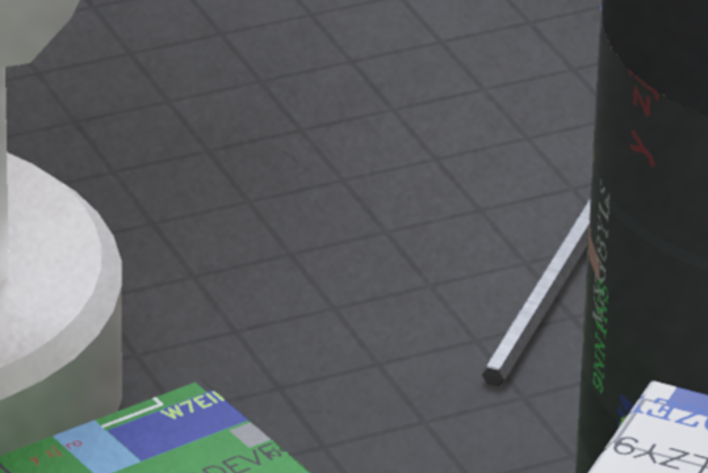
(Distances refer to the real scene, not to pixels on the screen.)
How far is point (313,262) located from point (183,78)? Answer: 79 millimetres
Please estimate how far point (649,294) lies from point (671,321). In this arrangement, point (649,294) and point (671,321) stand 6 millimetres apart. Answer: 6 millimetres
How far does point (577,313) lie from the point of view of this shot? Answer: 1058 millimetres
